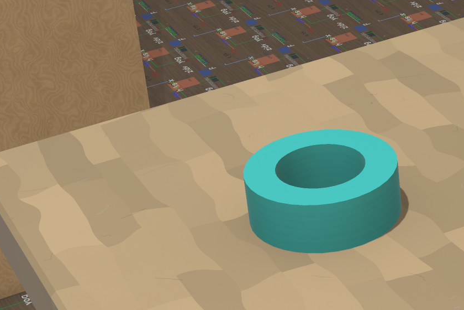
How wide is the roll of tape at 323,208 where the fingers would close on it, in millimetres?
53

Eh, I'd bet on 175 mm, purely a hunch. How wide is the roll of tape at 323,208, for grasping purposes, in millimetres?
53

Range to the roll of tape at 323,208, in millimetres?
539

